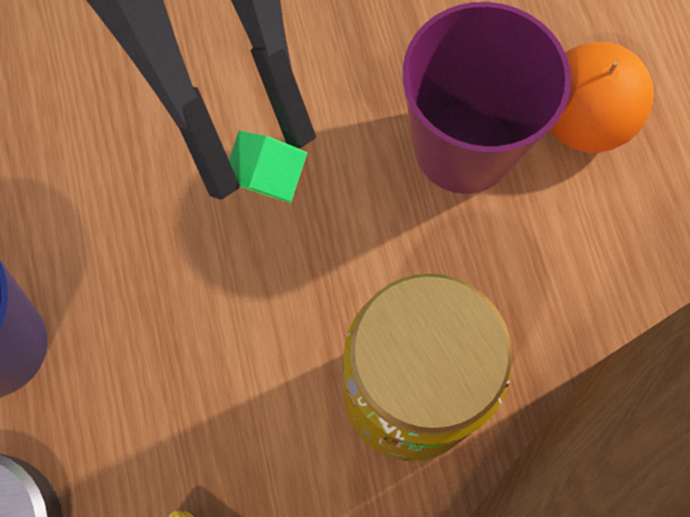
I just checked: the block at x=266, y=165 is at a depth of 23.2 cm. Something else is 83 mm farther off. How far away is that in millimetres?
315
